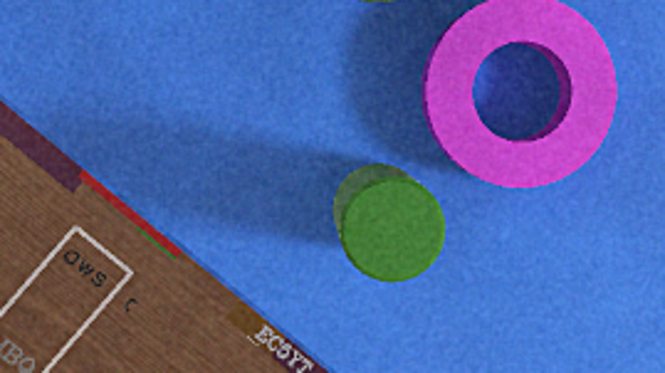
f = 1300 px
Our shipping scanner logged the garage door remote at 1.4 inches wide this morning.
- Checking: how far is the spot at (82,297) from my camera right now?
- 44.8 inches
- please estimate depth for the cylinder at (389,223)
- 14.3 inches
